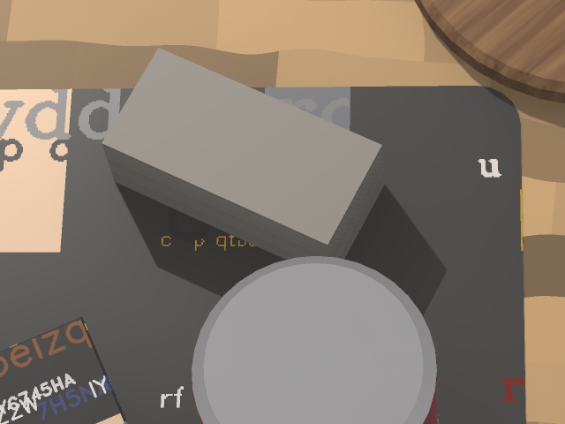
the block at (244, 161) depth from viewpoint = 30.8 in
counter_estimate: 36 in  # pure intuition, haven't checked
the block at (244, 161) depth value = 30.8 in
